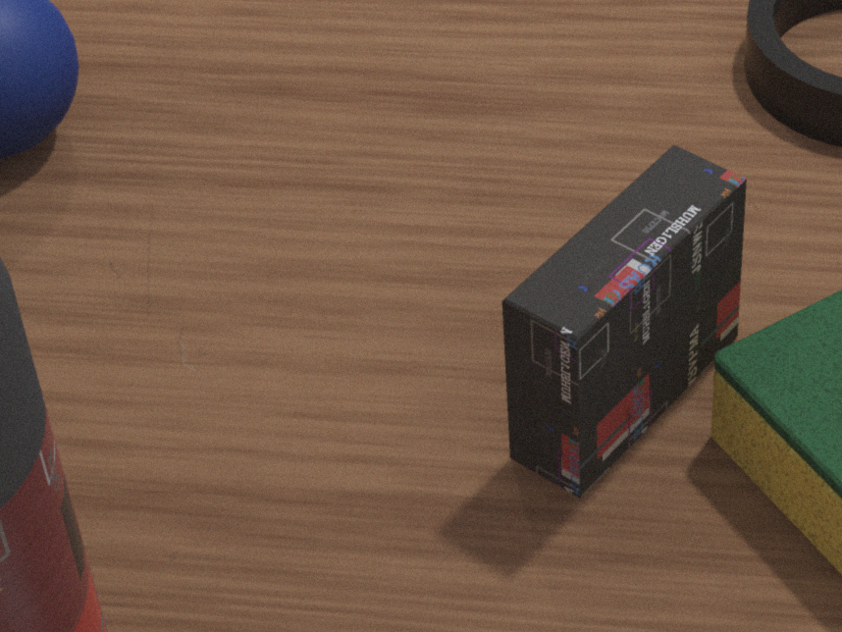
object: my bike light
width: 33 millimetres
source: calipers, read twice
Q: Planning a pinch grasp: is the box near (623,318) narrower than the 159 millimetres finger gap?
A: yes
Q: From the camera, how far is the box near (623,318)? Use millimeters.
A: approx. 628 millimetres
